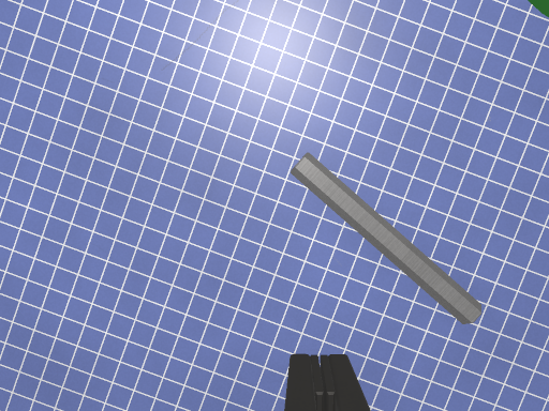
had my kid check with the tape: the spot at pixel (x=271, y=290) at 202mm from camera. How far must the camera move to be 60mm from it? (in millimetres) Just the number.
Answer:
142
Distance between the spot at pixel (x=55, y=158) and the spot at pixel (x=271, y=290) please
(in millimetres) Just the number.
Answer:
109
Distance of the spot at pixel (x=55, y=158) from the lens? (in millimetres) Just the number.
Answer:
200
